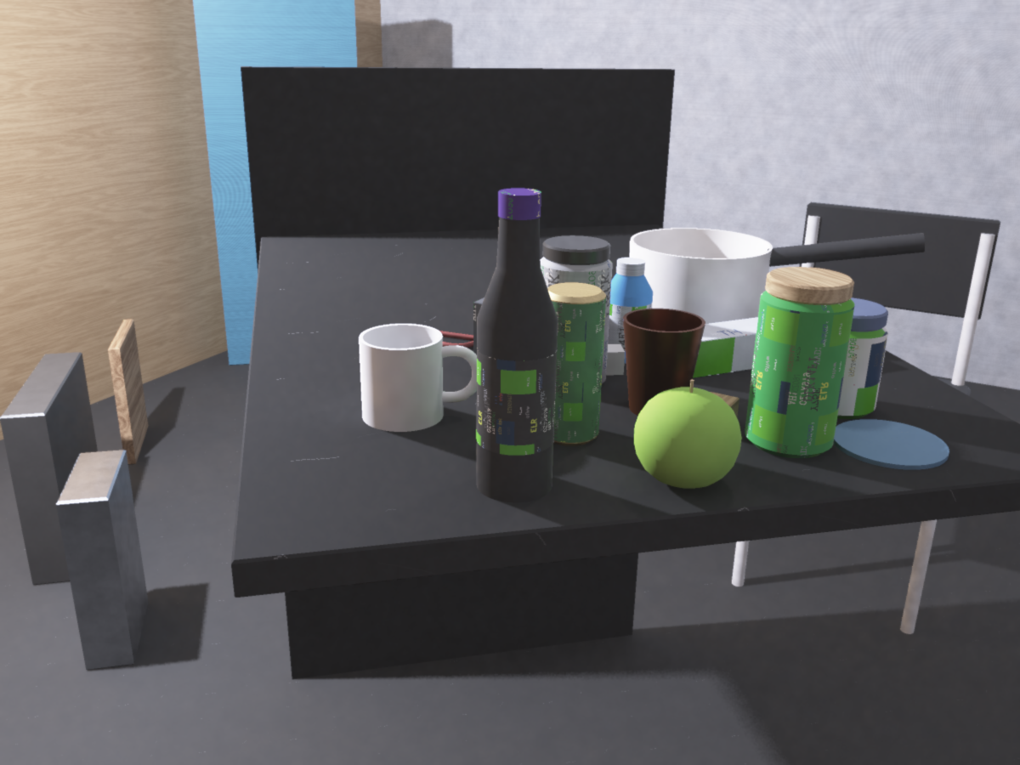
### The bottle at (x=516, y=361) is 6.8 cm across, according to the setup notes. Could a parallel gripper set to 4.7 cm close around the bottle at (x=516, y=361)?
No.

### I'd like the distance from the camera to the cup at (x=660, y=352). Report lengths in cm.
98

